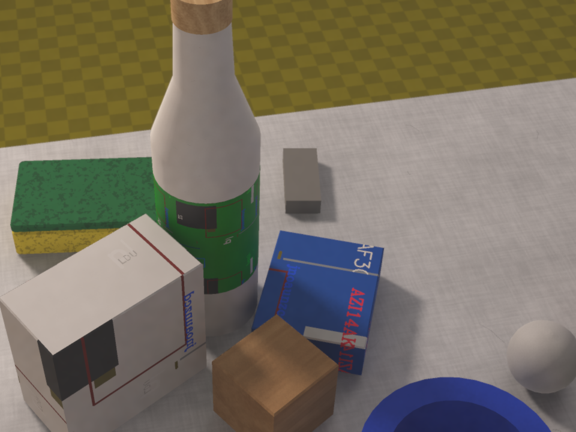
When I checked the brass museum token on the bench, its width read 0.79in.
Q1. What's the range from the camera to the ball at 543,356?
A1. About 23in

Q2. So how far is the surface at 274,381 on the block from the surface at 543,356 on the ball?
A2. About 6.2in

